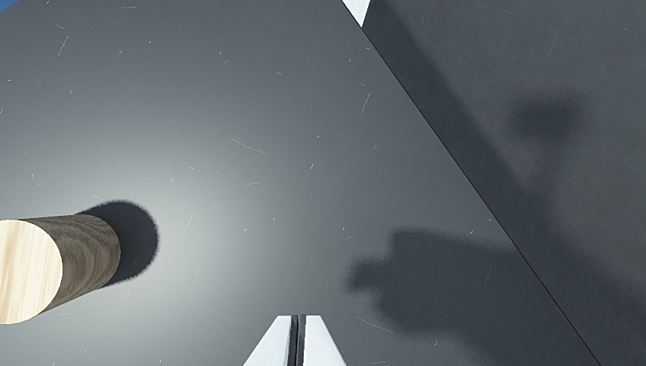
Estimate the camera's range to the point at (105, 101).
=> ~23cm
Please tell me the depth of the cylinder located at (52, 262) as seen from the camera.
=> ~17.2cm
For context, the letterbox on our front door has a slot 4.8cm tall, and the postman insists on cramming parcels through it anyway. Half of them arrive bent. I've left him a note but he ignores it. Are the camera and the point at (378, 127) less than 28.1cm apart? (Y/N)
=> Y
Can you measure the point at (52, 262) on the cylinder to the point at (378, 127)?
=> ~23.1cm
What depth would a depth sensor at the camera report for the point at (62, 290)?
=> ~17.5cm
